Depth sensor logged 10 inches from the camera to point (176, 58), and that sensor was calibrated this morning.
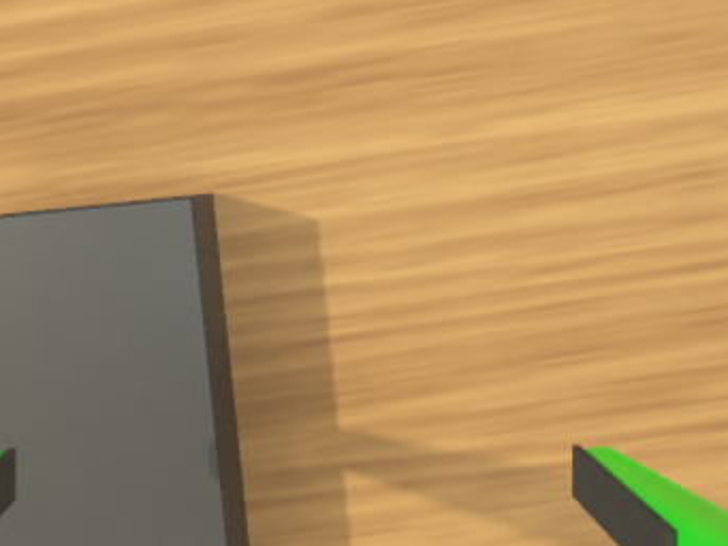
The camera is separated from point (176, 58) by 10 inches.
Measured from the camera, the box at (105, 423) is 9 inches away.
